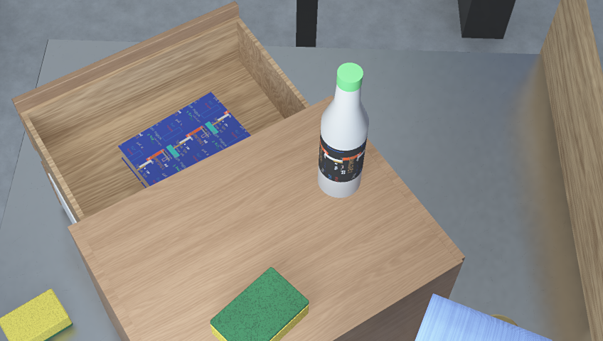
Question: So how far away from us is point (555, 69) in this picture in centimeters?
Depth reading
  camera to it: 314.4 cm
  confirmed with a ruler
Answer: 314.4

